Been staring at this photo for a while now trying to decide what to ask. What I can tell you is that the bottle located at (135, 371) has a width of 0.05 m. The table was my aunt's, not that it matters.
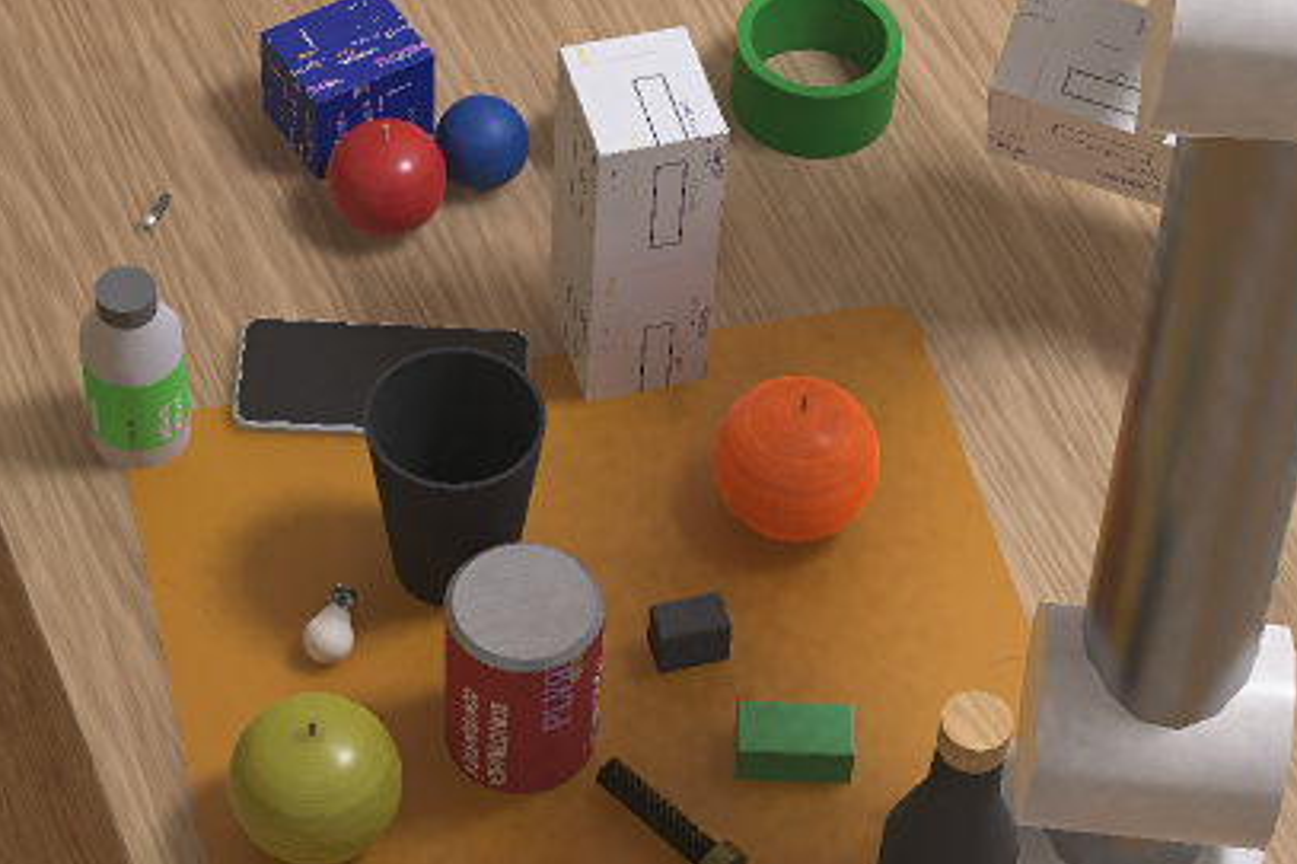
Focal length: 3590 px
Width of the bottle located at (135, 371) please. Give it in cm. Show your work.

Physical size = 5.0 cm, as given
Answer: 5.0 cm
